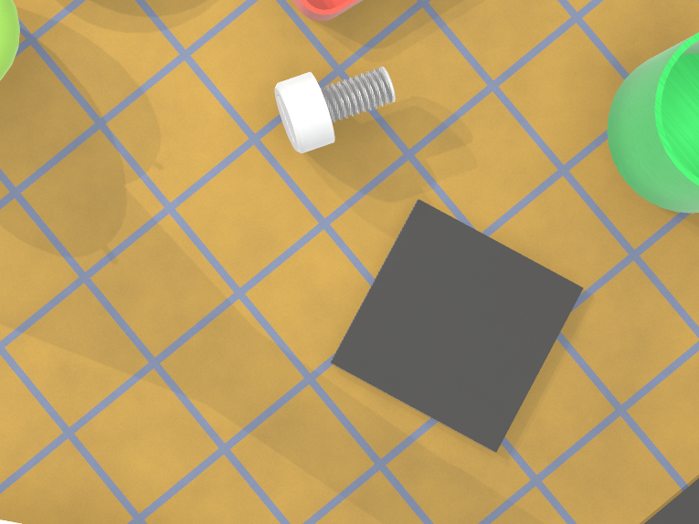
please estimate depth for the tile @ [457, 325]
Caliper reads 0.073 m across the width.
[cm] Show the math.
Physical size = 7.3 cm, as given
Opposite edges: (374, 281), (539, 370)
Apparent size = √((539 − 374)² + (370 − 281)²) = 187 px
Focal length ≈ 1970 px
Depth = focal length × physical size ÷ apparent size = 1970 × 7.3 ÷ 187 = 76.9 cm
